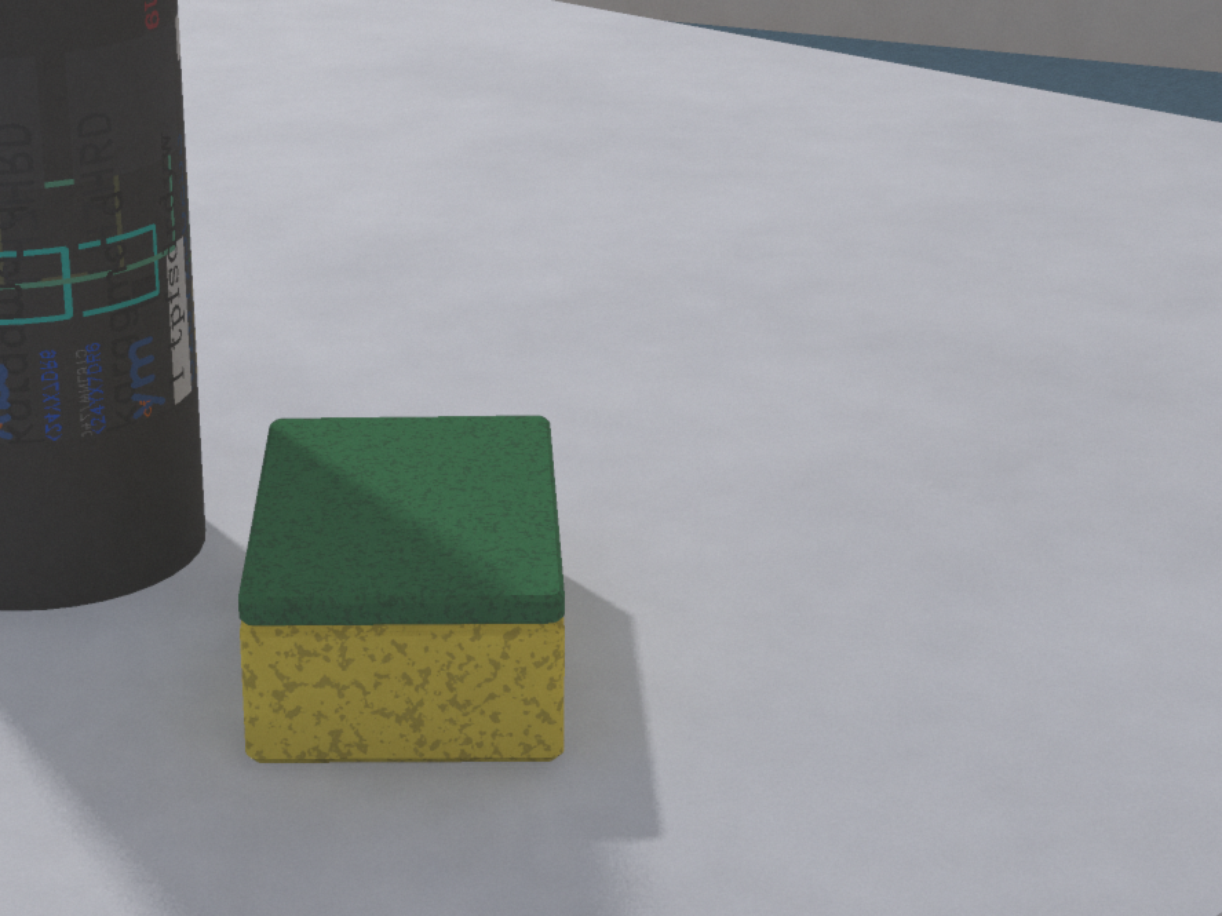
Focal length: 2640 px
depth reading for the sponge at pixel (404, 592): 19.8 inches
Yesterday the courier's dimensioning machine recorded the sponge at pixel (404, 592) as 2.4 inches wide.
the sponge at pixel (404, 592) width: 2.4 inches
